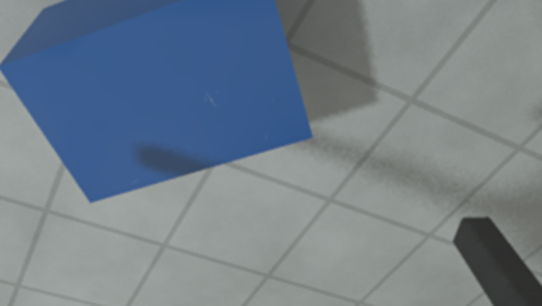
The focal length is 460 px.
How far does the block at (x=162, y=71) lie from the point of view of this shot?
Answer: 4.8 inches
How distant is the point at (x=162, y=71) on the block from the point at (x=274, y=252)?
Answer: 5.7 inches
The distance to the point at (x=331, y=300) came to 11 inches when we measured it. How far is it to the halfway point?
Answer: 5.5 inches
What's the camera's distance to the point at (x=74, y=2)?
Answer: 5.7 inches
